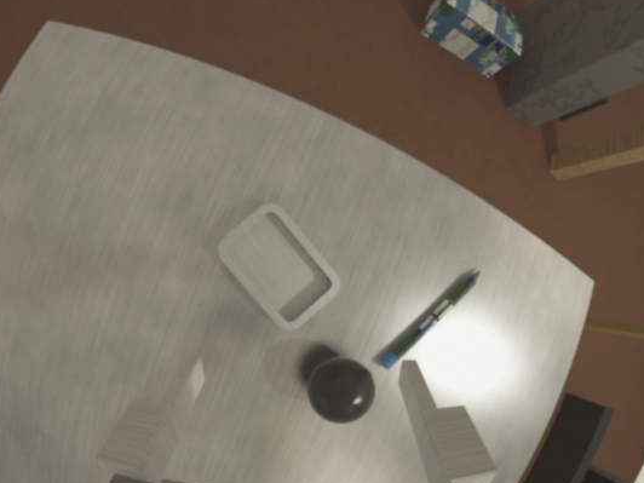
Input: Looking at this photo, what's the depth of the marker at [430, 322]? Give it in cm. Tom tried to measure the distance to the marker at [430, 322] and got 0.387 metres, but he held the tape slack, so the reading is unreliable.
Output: 29.8 centimeters.
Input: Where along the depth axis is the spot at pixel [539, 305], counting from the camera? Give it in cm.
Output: 34.6 centimeters.
